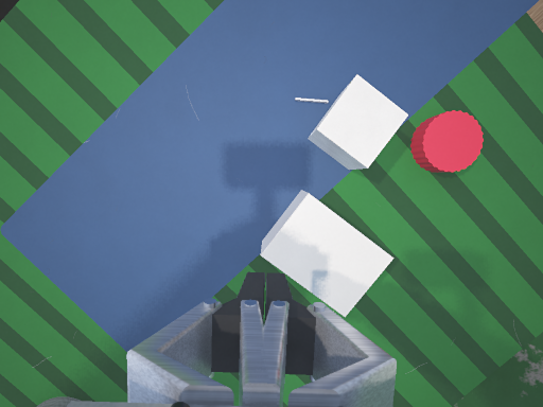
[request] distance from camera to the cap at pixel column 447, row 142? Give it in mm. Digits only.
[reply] 243
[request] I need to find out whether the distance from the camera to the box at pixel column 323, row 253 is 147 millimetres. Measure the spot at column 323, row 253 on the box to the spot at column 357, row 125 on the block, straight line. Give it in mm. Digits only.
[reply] 110
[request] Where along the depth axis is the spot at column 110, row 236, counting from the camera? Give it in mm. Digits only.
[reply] 272
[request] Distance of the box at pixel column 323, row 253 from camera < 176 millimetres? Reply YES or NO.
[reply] NO
